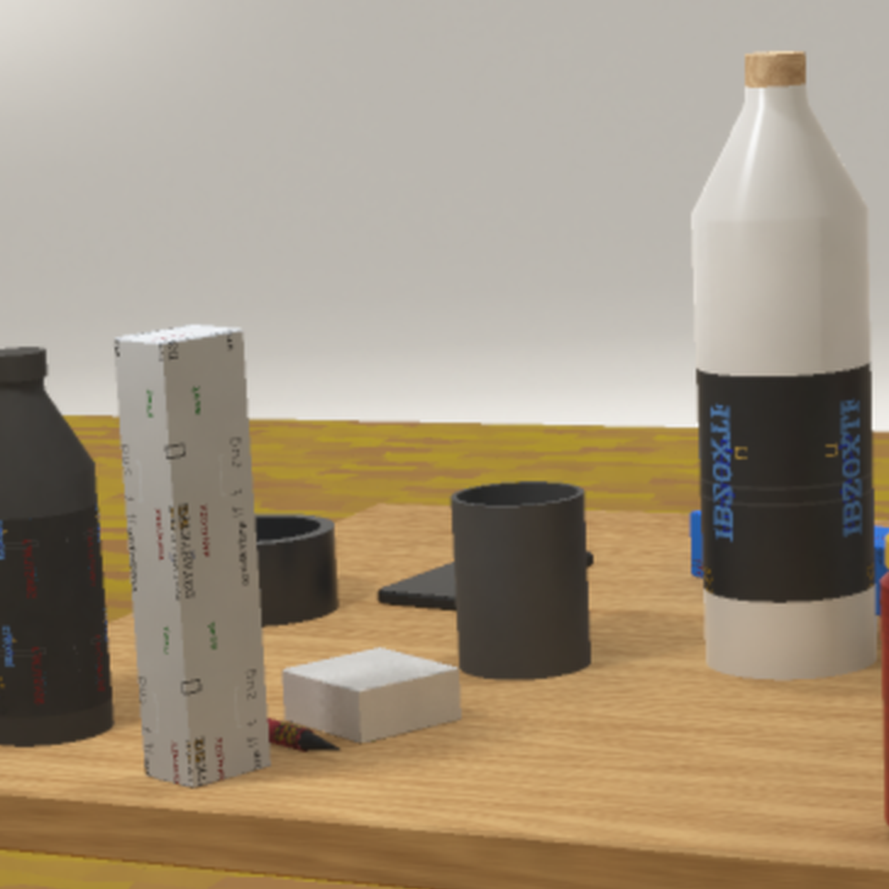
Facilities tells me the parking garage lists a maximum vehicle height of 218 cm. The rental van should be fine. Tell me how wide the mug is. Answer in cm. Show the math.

Depth ≈ 159.4 cm
Opposite edges: (454, 584), (586, 577)
Size in pixels = √((586 - 454)² + (584 - 577)²) = 132 px
Focal length ≈ 3080 px
Real size = depth · size in pixels / focal length = 159.4 · 132 / 3080 = 6.8 cm
